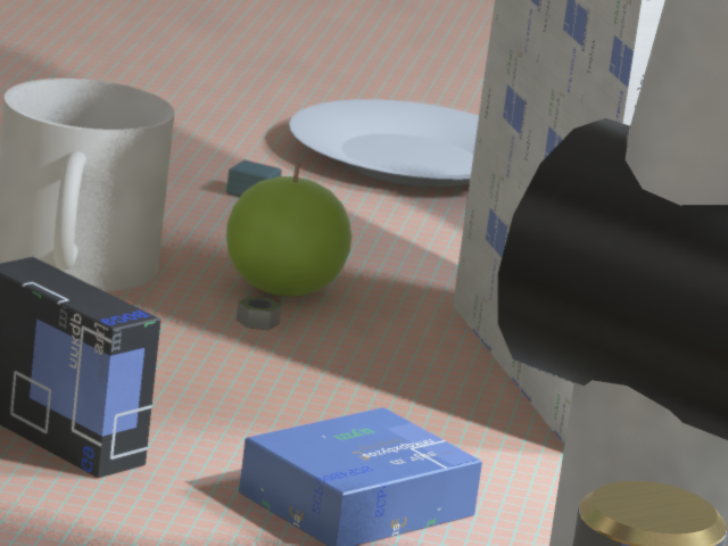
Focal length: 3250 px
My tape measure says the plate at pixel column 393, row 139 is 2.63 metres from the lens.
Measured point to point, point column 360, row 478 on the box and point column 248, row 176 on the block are 0.6 metres apart.
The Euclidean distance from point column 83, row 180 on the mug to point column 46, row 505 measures 0.37 metres.
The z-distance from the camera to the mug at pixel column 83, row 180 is 2.2 metres.
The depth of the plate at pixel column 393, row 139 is 2.63 metres.
